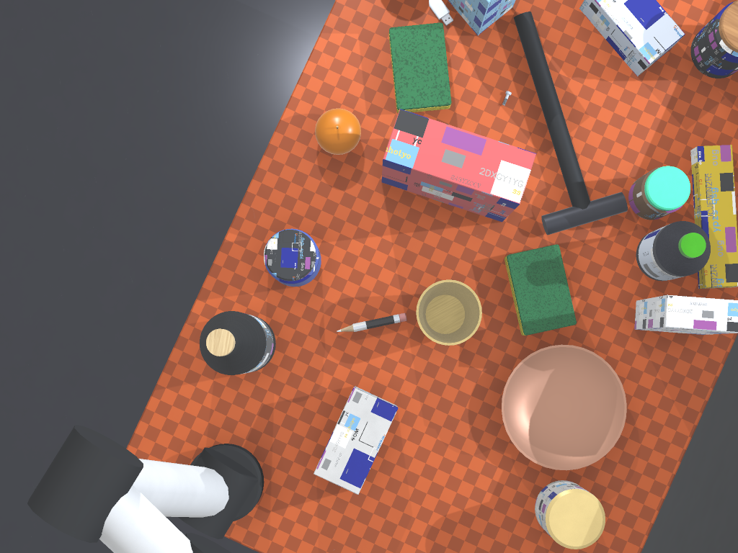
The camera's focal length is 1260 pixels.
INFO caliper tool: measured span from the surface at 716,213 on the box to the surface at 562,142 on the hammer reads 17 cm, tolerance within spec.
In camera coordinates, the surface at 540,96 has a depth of 129 cm.
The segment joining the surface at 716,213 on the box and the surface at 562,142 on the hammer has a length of 17 cm.
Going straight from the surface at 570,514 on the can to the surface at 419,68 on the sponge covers 47 cm.
